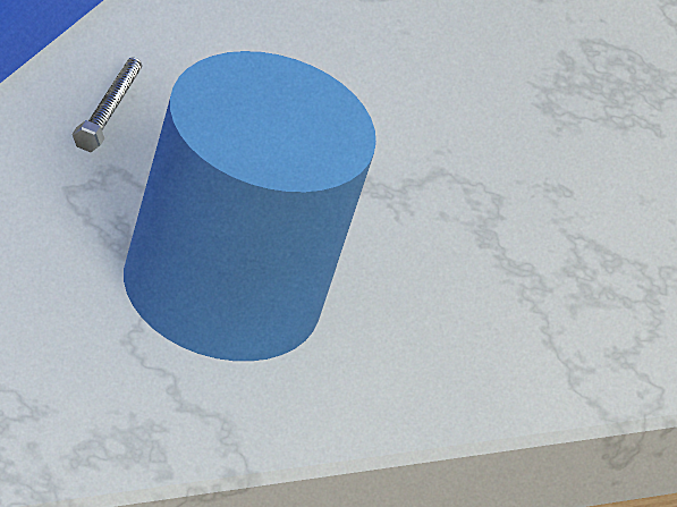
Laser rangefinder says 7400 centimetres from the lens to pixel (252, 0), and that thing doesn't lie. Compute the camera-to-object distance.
That 7400 centimetres doesn't fit this picture. I'd estimate 81.4 centimetres.
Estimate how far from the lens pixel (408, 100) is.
80 centimetres
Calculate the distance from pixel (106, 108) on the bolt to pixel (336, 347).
8.4 centimetres
